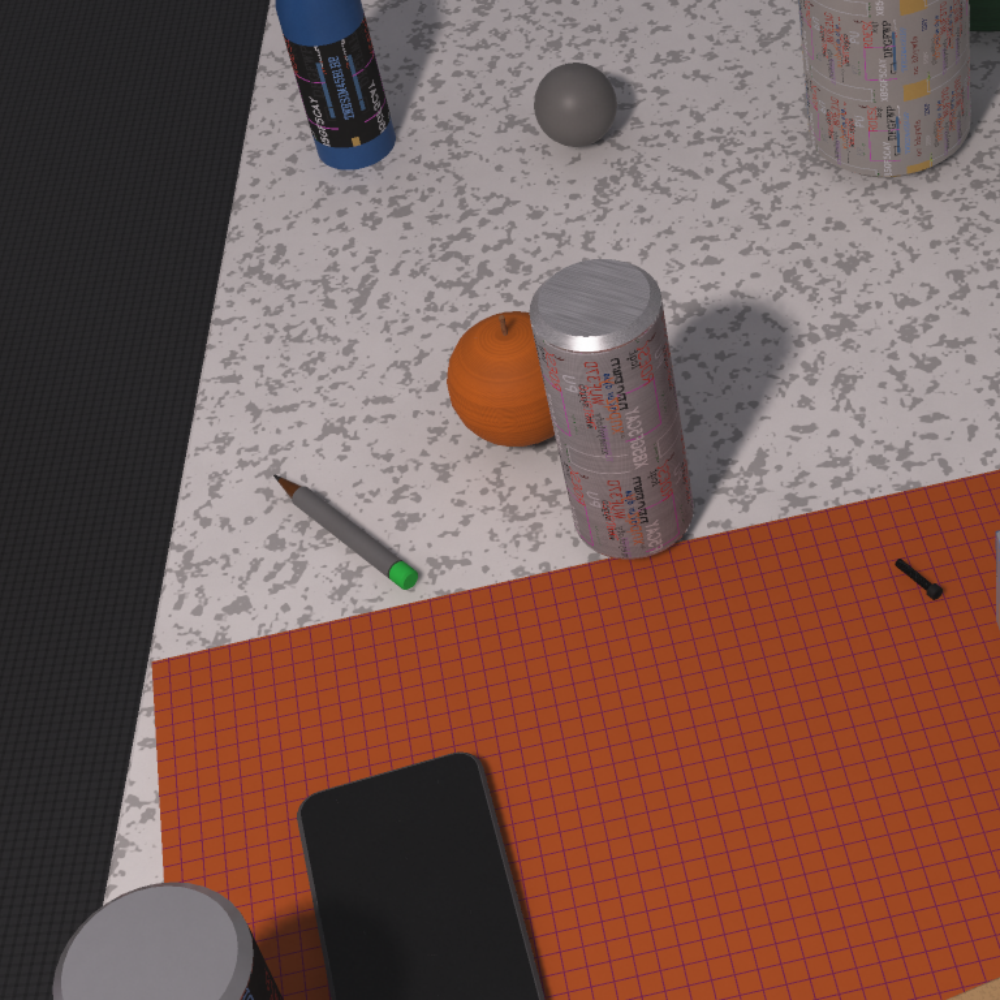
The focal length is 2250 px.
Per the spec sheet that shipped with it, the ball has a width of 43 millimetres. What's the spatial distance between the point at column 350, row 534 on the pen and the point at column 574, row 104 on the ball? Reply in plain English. It comes to 286 millimetres.
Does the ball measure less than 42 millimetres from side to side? no
